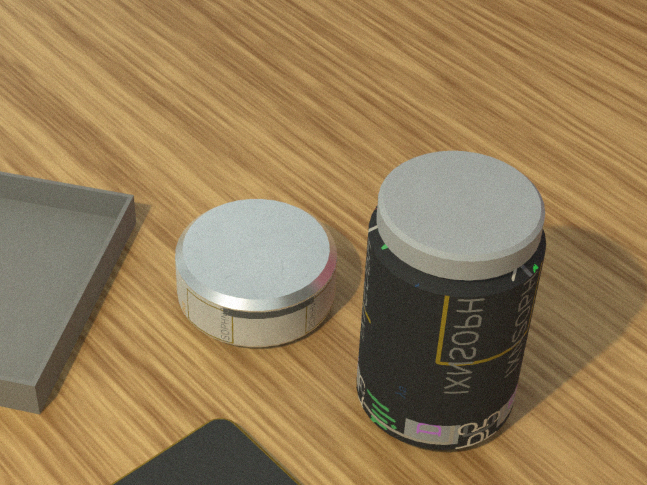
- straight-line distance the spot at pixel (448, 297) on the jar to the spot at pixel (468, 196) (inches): 2
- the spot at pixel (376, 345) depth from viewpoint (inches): 23
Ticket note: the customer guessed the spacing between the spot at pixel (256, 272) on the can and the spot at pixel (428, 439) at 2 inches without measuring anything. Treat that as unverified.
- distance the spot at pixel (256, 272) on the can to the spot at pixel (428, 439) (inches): 5
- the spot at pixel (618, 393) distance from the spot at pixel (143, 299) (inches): 10
